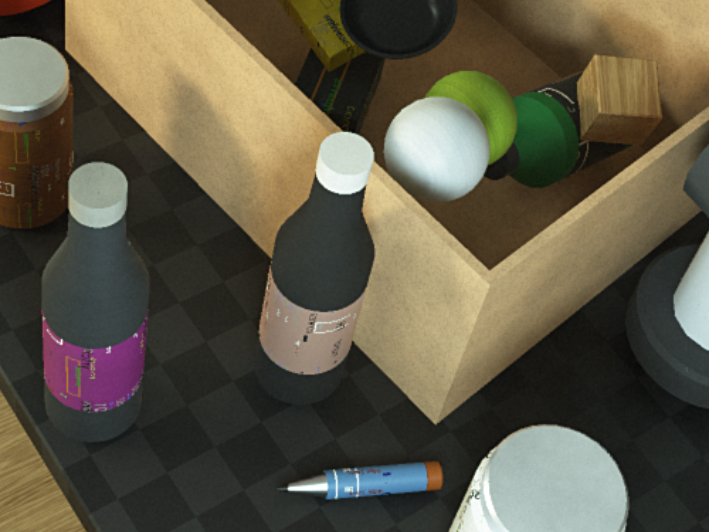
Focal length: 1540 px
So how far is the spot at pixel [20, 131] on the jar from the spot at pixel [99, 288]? around 165 millimeters
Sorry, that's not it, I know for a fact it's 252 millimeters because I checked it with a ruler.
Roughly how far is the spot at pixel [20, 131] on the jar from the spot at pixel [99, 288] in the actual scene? 252 millimeters
